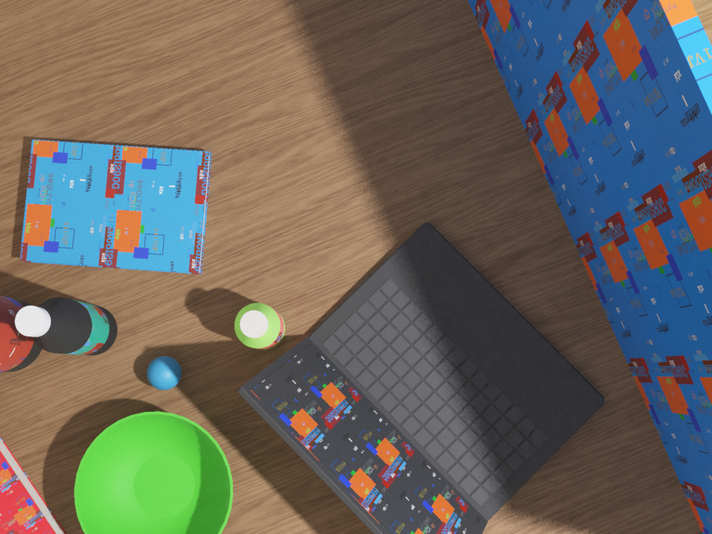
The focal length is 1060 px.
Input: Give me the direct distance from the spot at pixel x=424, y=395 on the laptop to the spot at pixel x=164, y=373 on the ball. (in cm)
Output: 30.3
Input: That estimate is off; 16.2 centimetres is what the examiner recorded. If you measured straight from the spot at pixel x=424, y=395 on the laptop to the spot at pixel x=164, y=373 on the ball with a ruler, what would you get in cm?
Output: 16.2
